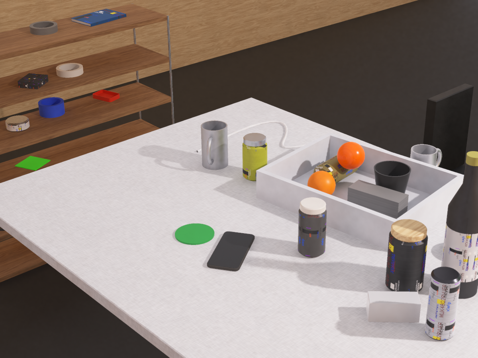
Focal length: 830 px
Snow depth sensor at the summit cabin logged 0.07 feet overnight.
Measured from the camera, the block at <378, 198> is 6.4 feet away.
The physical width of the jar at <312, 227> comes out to 0.2 feet.
